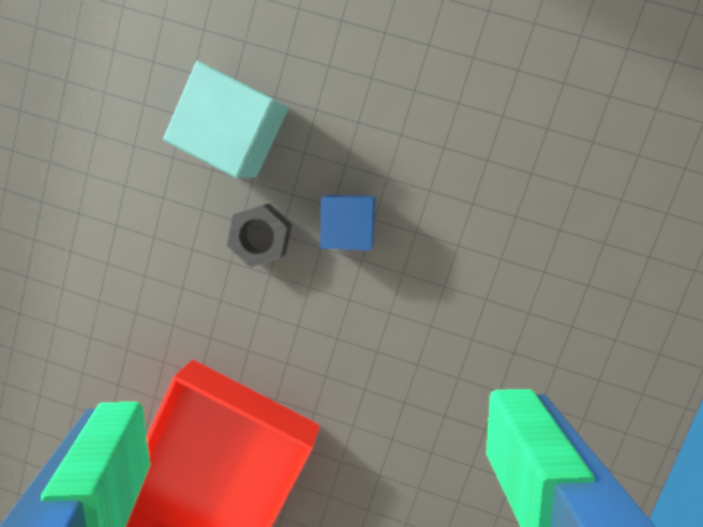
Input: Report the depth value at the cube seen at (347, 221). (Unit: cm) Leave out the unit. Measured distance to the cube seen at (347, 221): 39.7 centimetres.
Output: 39.7
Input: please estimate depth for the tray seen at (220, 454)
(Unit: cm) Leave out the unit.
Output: 46.5
